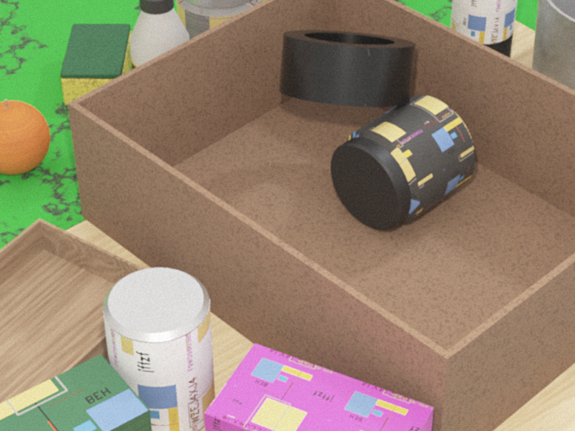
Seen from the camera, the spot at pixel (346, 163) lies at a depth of 45.9 inches.
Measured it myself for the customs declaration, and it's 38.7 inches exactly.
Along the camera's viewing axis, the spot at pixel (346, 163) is 38.7 inches out.
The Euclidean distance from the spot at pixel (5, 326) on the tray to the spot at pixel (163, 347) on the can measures 6.9 inches.
